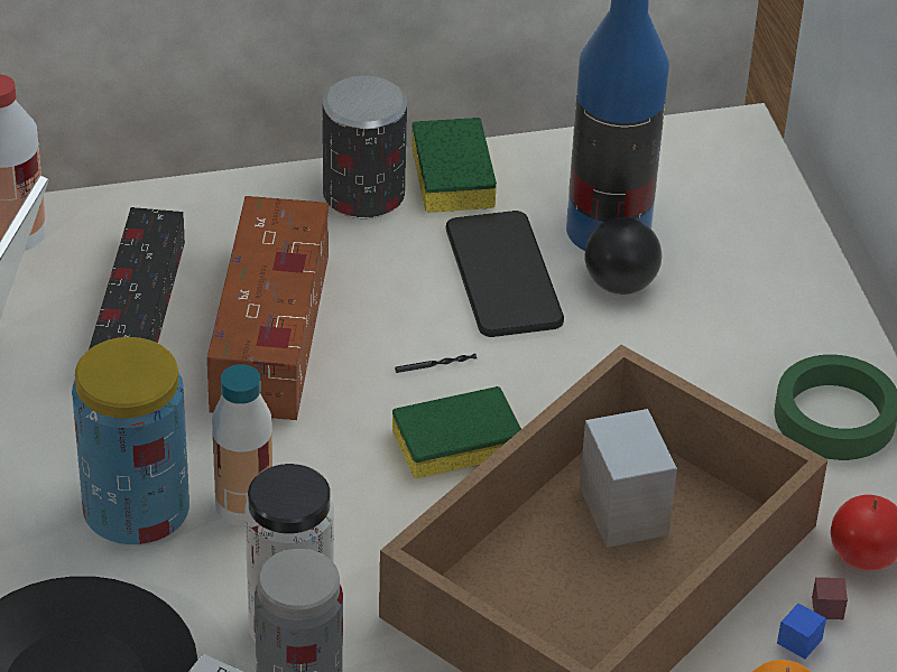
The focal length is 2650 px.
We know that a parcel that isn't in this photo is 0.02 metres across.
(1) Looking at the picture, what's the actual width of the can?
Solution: Approx. 0.07 metres.
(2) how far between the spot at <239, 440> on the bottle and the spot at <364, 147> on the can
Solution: Approx. 0.38 metres.
